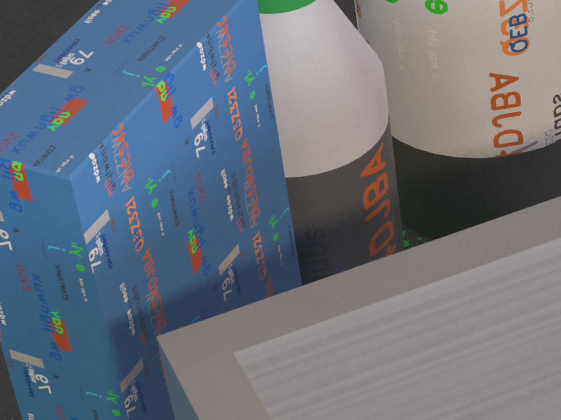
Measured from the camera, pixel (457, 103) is 67.1 cm away.
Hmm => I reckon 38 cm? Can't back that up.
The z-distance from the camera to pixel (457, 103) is 67.1 cm.
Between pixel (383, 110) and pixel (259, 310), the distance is 18.4 cm.
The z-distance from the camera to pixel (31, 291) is 50.8 cm.
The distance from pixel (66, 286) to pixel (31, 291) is 1.3 cm.
